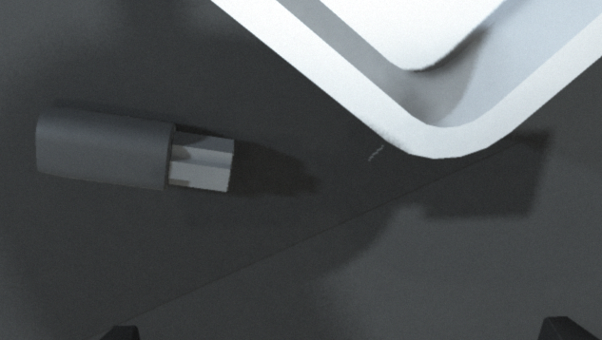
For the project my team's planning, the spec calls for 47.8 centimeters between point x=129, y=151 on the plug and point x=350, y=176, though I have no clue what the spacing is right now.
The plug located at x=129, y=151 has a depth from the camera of 14.7 centimeters.
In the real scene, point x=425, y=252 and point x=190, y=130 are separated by 7.9 centimeters, point to point.
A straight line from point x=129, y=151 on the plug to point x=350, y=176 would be 5.8 centimeters long.
